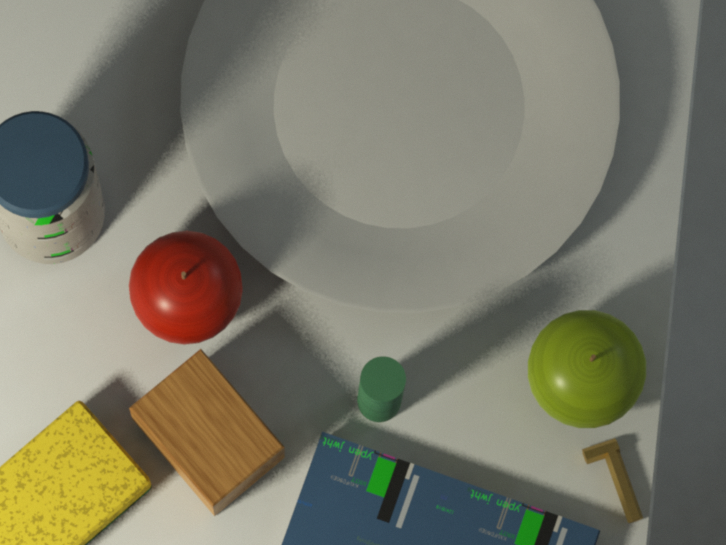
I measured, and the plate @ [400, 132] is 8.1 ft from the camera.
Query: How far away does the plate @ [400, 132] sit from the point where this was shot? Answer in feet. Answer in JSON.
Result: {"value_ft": 8.1}
